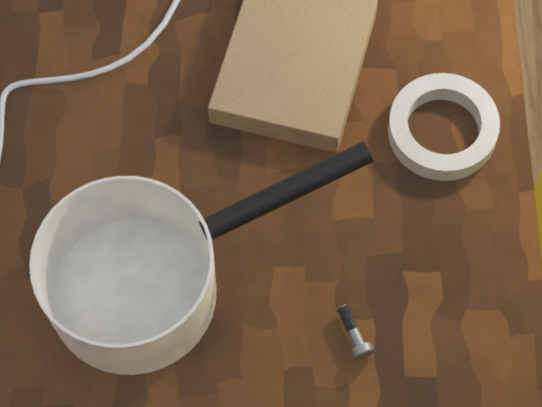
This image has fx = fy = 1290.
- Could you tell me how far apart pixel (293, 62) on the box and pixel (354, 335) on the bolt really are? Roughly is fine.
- 0.3 m
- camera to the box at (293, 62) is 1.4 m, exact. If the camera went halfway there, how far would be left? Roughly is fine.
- 0.7 m
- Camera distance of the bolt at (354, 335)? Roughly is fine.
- 1.3 m
